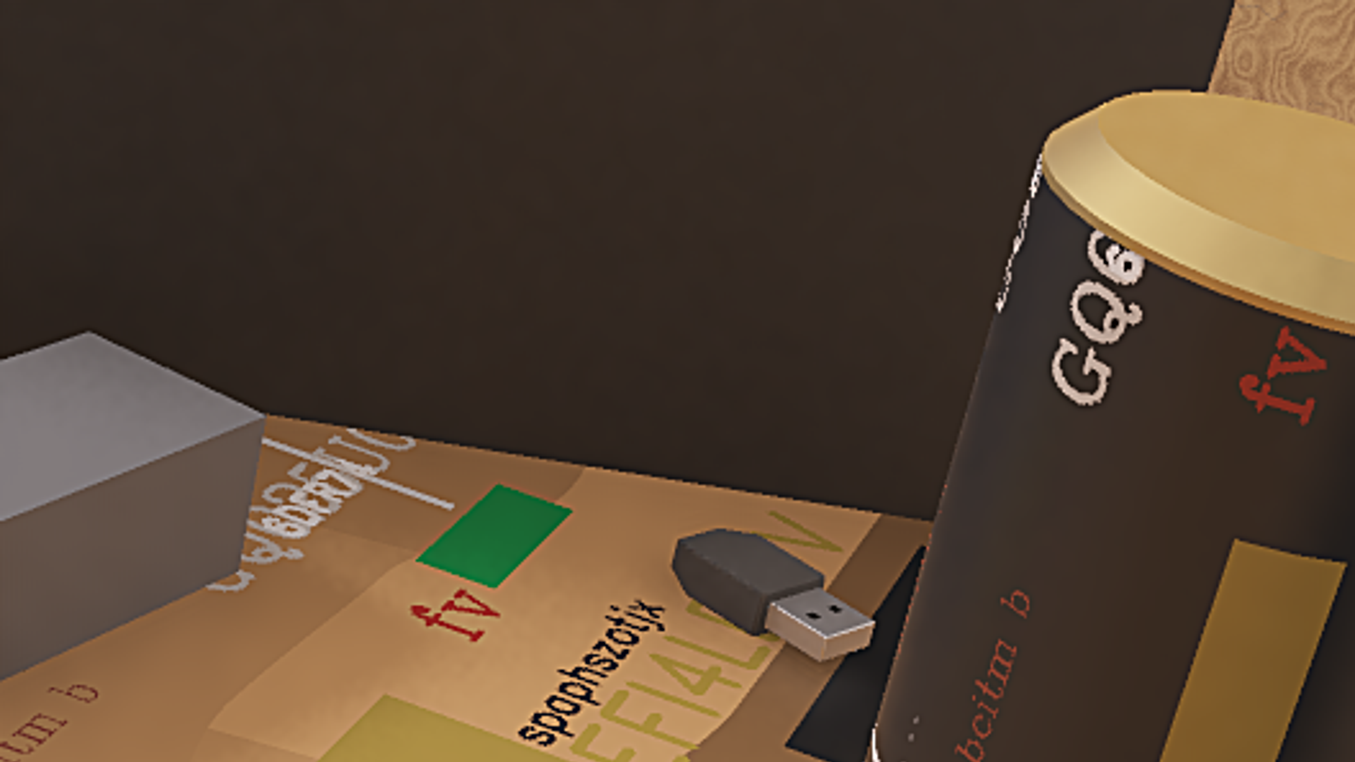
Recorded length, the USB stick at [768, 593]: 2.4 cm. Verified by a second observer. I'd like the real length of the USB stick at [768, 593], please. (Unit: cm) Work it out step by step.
Physical size ~ 2.4 cm (as stated)
No estimate is needed, so the answer is 2.4 cm.
